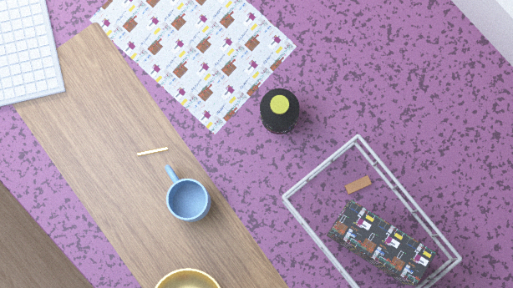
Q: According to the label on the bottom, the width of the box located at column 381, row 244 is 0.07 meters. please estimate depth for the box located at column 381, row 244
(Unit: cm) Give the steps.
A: True size ≈ 7.0 cm, as given
Edges: (370, 262), (393, 225)
Apparent size = √((393 - 370)² + (262 - 225)²) = 44 px
Focal length ≈ 1300 px
Distance = focal length · true size / apparent size = 1300 · 7.0 / 44 = 206.8 cm
